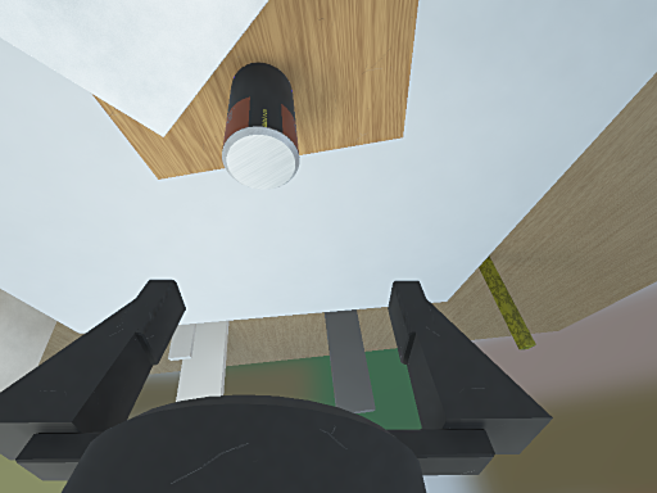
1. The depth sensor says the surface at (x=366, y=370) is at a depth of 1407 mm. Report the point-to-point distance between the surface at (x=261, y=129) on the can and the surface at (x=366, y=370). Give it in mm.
1415 mm.
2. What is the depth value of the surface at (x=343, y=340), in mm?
1482 mm.
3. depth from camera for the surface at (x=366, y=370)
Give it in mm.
1407 mm.
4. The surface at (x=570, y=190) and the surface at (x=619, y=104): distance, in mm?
1506 mm.
